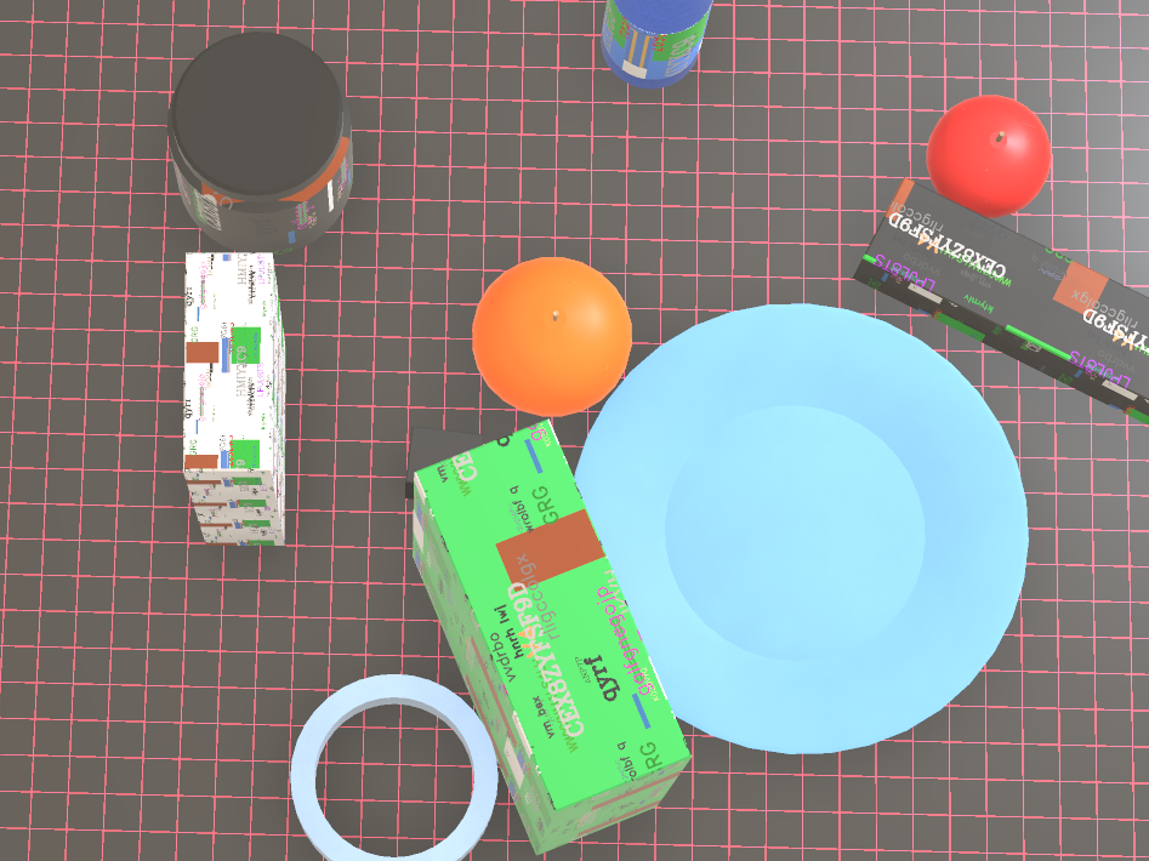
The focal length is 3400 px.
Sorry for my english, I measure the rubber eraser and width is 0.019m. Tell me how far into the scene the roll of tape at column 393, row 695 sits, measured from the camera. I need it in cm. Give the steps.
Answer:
True size: about 9.9 cm
Edge pixels: (320, 852), (468, 705)
Size in pixels = sqrt((468 - 320)^2 + (852 - 705)^2) = 209 px
Depth = focal length * true size / size in pixels = 3400 * 9.9 / 209 = 161.1 cm
